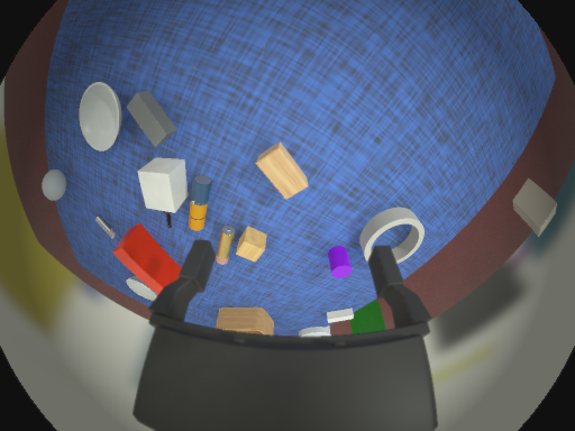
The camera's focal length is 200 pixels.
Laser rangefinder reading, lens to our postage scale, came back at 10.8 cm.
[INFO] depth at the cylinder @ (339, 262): 24.8 cm
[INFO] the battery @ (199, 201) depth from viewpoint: 20.3 cm
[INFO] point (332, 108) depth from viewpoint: 16.3 cm
